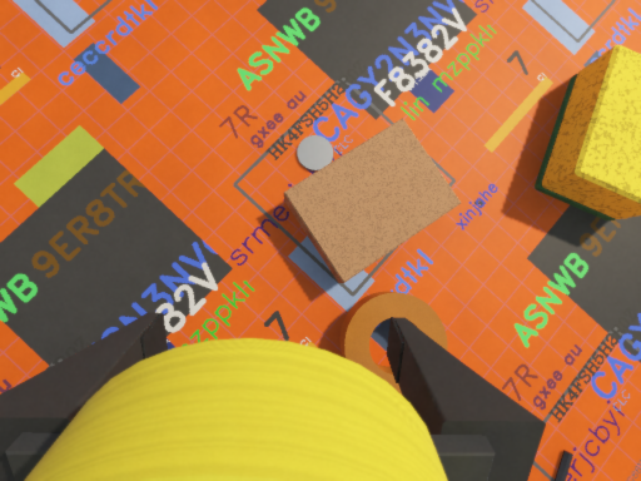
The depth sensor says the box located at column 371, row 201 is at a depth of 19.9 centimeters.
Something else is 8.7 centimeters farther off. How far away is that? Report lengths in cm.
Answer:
It works out to 28.6 centimeters.
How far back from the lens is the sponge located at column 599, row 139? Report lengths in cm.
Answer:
That's 20.1 centimeters.
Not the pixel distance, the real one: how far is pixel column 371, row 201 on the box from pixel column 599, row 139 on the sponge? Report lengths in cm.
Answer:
I get 13.8 centimeters.
